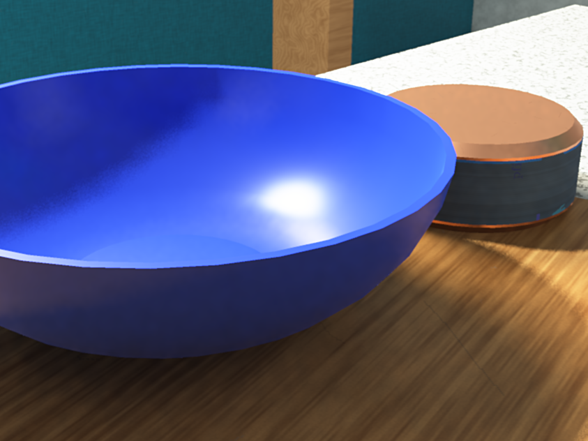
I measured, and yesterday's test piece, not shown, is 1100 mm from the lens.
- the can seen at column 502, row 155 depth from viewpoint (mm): 368
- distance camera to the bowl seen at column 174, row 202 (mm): 383
